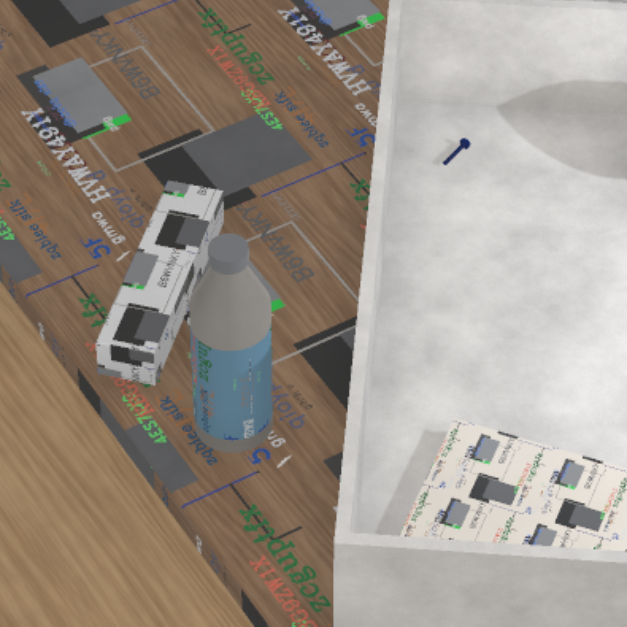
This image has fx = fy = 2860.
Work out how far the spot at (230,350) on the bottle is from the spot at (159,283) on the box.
Roughly 18 centimeters in a straight line.
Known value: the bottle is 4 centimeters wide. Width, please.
No need to estimate: it's 4 centimeters.
